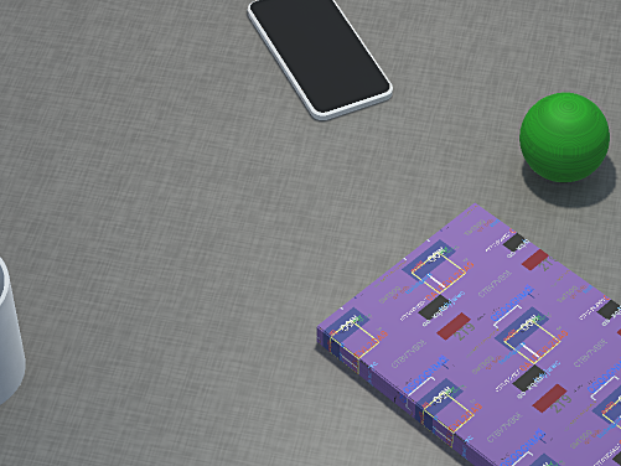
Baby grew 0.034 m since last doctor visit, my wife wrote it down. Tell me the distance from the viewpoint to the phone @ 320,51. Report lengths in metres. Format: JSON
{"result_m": 1.63}
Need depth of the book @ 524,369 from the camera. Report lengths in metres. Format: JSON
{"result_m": 1.41}
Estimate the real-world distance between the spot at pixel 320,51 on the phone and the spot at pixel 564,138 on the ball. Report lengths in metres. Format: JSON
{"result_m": 0.23}
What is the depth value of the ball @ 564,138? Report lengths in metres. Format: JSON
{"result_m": 1.49}
